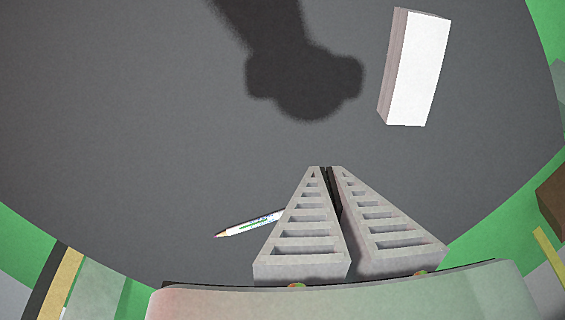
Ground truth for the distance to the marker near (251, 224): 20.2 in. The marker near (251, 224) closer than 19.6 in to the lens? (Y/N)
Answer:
N.
